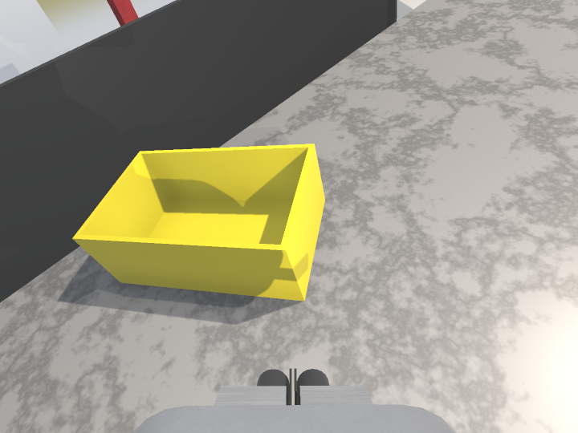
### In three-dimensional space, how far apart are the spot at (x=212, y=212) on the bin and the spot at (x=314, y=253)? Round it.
I get 0.14 m.

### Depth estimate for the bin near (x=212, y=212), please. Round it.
It's 0.4 m away.

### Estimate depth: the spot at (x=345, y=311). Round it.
Approximately 0.28 m.

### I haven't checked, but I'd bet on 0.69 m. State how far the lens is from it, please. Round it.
About 0.28 m from the camera.

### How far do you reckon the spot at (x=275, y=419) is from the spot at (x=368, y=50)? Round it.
Estimated: 0.63 m.

